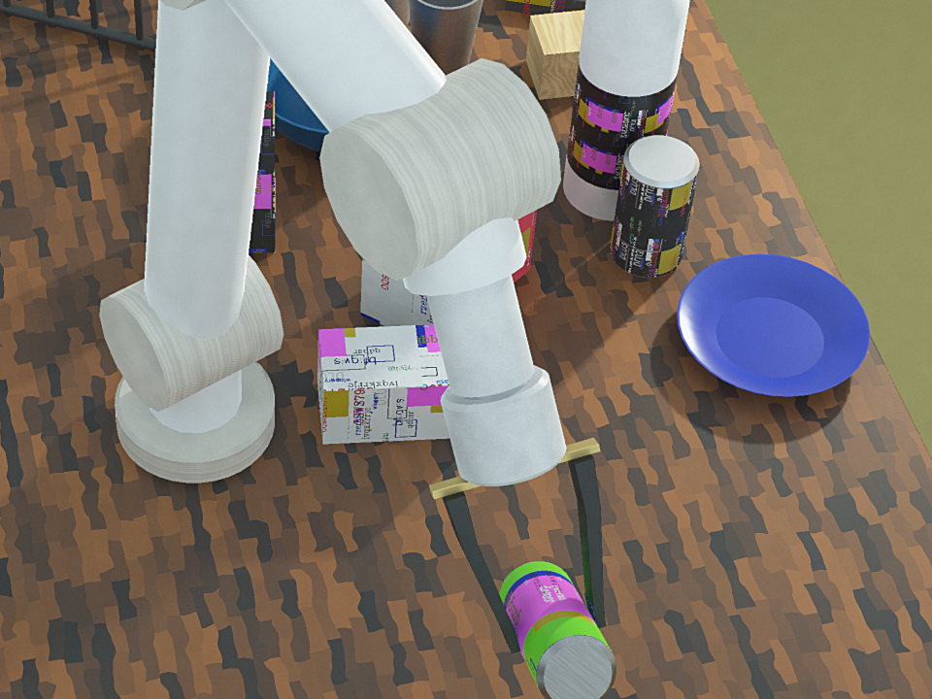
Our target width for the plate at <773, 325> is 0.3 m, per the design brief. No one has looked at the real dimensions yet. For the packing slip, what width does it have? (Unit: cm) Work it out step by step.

Distance from the camera ≈ 200.3 cm
Opposite edges: (678, 309), (869, 341)
Span in pixels = √((869 - 678)² + (341 - 309)²) = 194 px
Focal length ≈ 2280 px
Actual span = distance from the camera × span in pixels / focal length = 200.3 × 194 / 2280 = 17.0 cm
